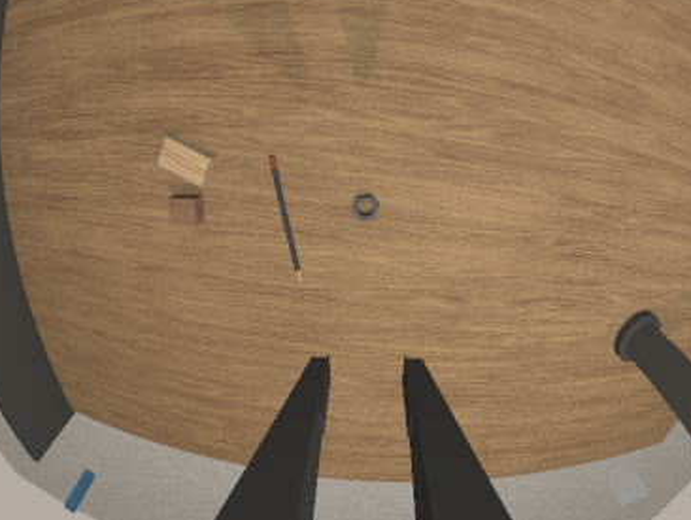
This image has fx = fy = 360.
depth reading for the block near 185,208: 370 millimetres
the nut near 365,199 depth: 364 millimetres
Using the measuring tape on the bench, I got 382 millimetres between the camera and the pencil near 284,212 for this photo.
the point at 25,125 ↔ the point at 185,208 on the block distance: 334 millimetres
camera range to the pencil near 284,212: 382 millimetres
